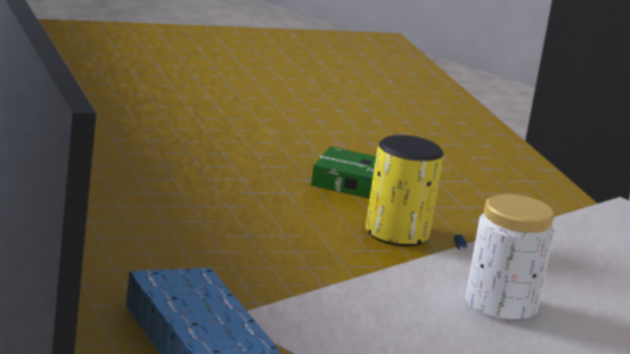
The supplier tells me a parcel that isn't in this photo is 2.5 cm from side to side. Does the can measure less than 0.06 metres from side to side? no
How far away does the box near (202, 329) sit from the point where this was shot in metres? 1.71
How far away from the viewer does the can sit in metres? 2.04
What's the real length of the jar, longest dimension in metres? 0.13
